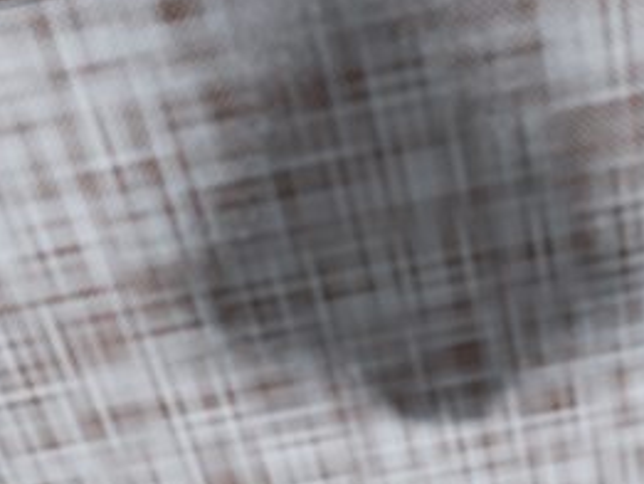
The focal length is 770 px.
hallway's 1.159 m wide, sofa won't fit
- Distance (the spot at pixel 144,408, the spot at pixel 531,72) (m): 0.108
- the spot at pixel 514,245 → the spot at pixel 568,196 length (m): 0.015
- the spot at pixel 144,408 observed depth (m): 0.174
